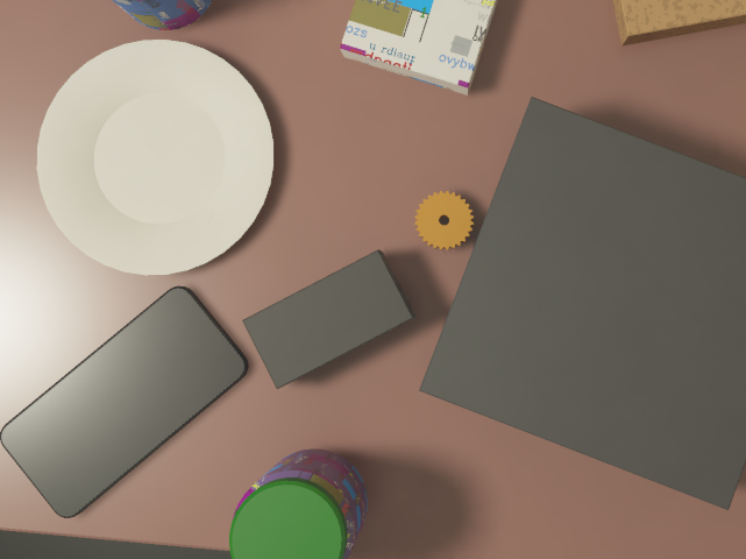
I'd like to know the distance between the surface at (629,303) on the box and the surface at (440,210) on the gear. roughly 14.5 centimeters
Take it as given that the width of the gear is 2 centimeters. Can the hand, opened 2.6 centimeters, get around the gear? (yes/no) yes
